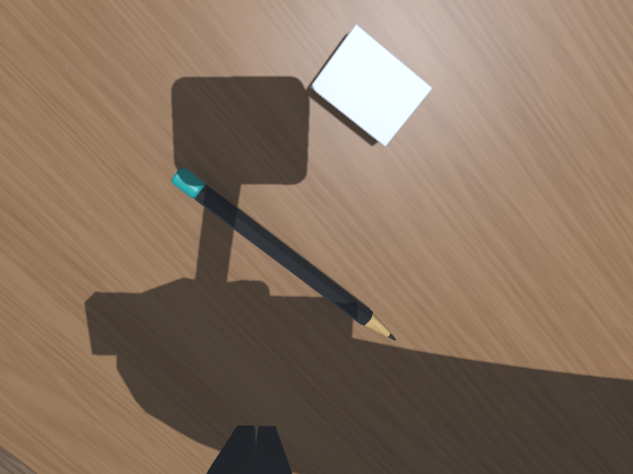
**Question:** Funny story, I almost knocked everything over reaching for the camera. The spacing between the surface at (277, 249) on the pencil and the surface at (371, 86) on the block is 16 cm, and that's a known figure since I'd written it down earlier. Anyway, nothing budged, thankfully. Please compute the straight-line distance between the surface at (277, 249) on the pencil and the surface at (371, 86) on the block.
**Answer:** Straight line: 16 cm.

